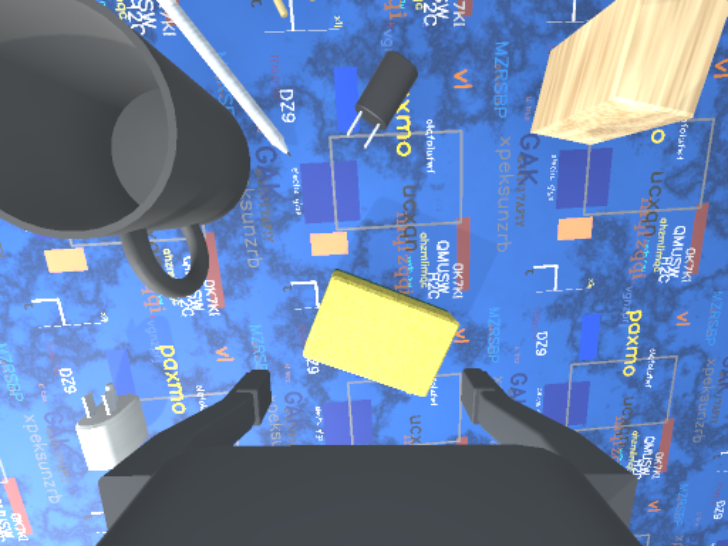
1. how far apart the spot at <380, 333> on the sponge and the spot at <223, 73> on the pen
18.4 cm
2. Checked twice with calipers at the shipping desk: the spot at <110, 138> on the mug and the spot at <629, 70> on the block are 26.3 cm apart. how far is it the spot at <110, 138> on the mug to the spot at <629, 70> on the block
26.3 cm
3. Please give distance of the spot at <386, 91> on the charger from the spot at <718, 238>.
25 cm
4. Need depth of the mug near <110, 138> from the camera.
18.1 cm
